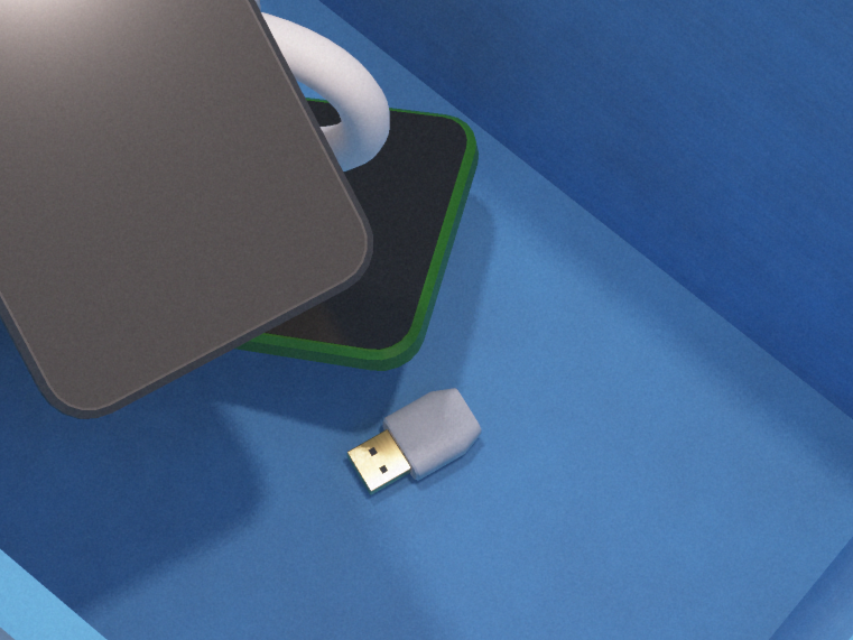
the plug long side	32 millimeters.
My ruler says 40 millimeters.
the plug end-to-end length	40 millimeters.
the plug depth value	737 millimeters.
